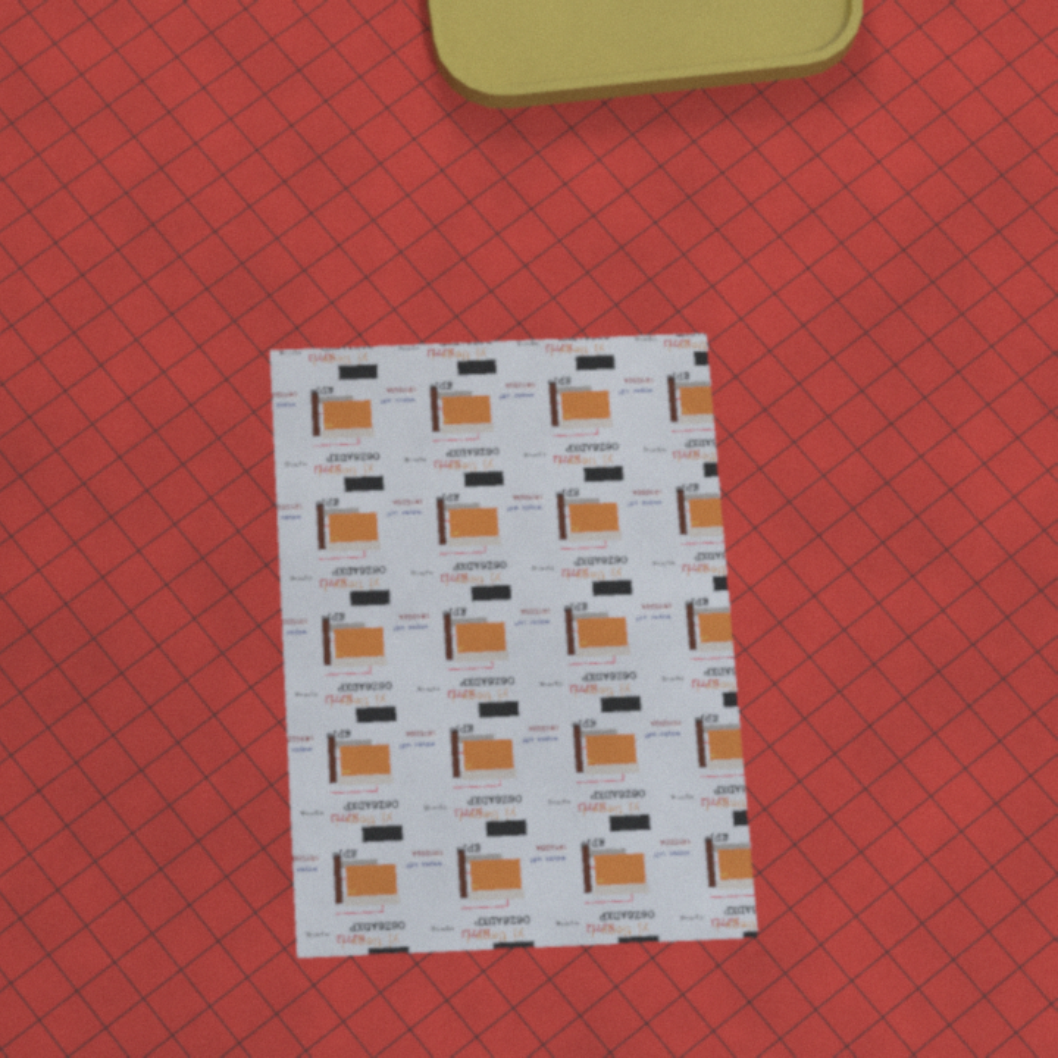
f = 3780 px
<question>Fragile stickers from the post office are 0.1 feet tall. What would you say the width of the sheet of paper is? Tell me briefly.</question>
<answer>roughly 0.7 feet</answer>
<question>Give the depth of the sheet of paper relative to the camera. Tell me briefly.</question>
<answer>5.8 feet from the camera.</answer>
